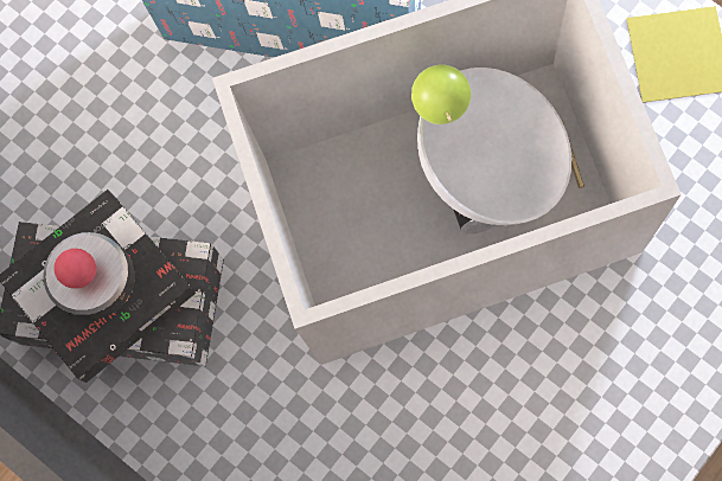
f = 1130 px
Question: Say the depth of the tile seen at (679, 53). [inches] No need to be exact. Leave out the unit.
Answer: 51

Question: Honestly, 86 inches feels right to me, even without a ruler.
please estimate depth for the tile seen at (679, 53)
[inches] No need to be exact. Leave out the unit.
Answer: 51

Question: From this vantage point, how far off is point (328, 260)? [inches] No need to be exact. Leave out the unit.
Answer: 50

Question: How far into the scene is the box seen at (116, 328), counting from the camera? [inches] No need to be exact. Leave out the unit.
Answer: 46

